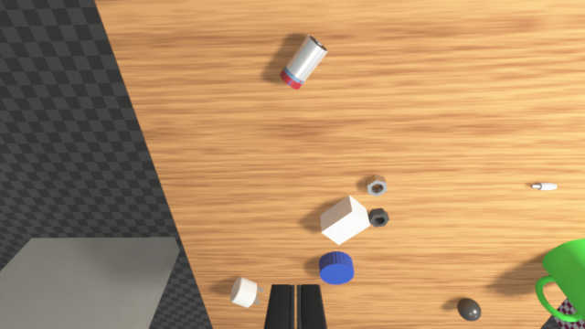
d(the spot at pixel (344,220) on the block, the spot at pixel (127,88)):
0.32 m
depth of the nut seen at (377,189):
0.42 m
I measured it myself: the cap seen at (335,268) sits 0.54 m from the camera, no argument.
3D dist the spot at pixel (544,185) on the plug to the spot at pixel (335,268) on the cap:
0.34 m
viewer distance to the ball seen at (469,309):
0.6 m
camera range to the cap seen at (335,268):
0.54 m
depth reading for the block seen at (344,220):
0.46 m
